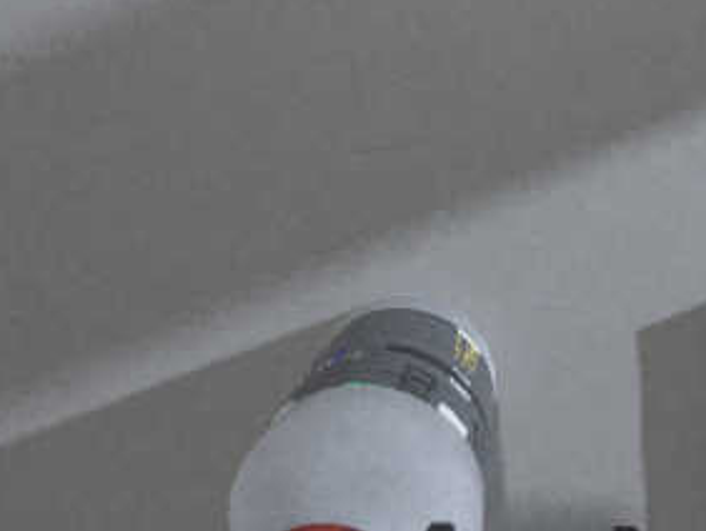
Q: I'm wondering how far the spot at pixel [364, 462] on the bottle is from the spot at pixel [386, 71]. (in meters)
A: 0.128
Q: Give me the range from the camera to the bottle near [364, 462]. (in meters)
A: 0.18
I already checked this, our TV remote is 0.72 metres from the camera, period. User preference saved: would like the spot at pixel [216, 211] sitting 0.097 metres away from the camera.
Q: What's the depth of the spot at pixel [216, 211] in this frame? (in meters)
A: 0.288
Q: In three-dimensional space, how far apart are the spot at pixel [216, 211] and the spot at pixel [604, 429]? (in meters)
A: 0.128
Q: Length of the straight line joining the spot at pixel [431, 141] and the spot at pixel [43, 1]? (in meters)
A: 0.107
